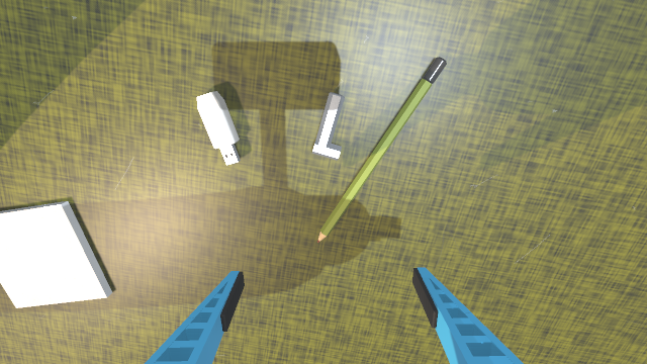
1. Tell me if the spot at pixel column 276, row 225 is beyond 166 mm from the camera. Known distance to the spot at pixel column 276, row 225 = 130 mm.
no
